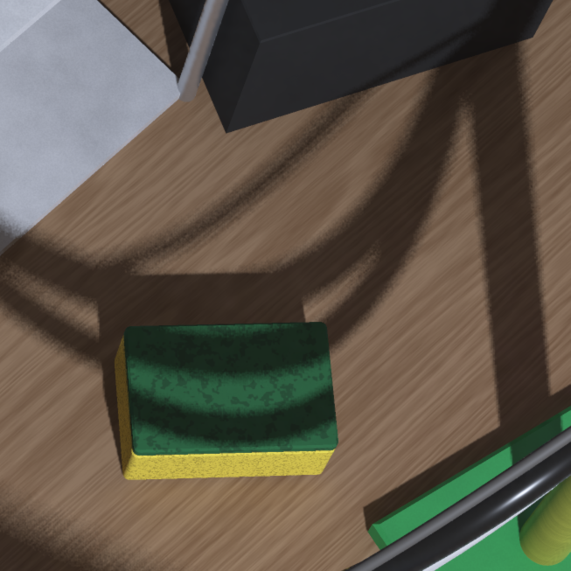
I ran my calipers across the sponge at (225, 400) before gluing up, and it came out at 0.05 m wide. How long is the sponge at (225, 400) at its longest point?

0.07 m.

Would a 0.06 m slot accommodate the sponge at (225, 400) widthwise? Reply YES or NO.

YES

